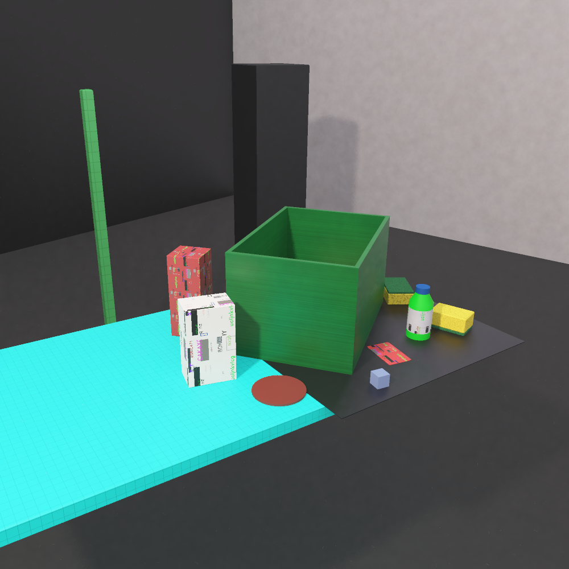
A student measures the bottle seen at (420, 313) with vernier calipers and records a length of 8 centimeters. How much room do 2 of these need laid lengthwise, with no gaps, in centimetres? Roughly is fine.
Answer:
That would be 16 centimeters.
